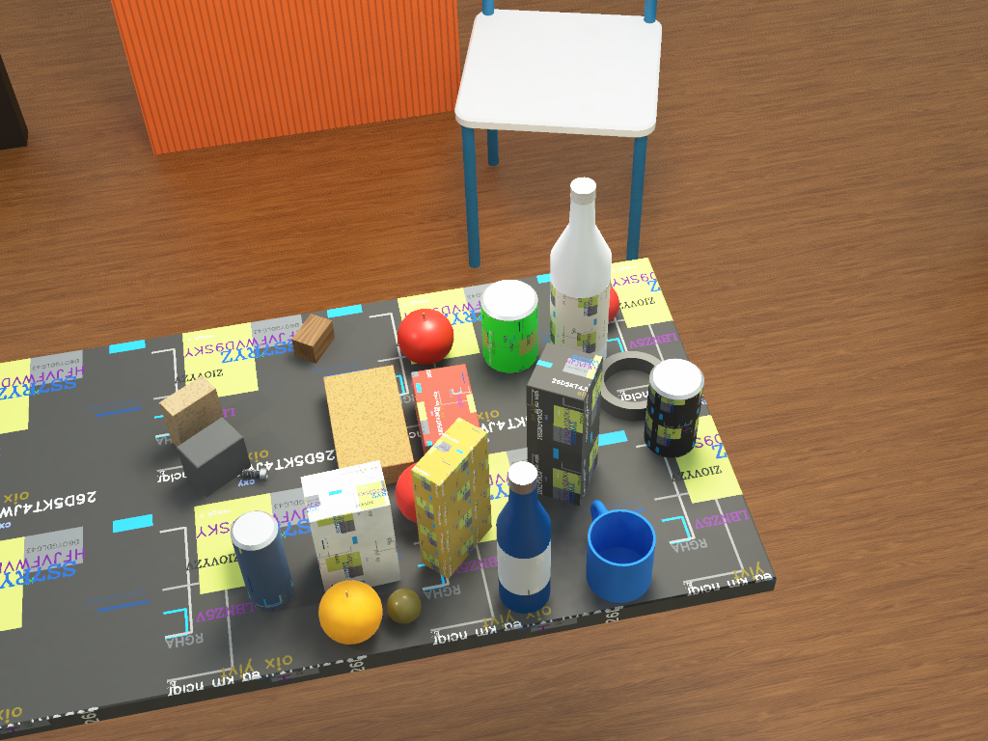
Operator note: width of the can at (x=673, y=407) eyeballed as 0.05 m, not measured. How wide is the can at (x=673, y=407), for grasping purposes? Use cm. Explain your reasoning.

Distance ≈ 163.0 cm
Edge pixels: (647, 405), (700, 411)
Apparent size = √((700 − 647)² + (411 − 405)²) = 53 px
Focal length ≈ 1340 px
Actual size = distance × apparent size ÷ focal length = 163.0 × 53 ÷ 1340 = 6.4 cm
